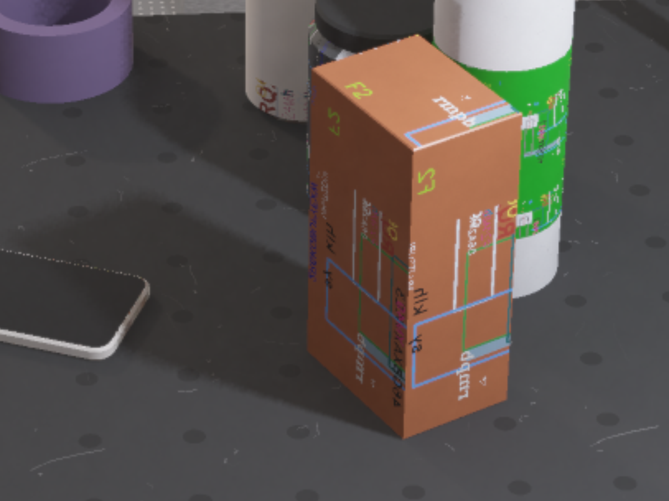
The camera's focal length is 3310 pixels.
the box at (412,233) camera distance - 1.69 m
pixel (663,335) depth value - 1.84 m
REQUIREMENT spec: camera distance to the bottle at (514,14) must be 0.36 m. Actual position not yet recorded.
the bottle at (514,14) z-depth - 1.77 m
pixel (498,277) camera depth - 1.74 m
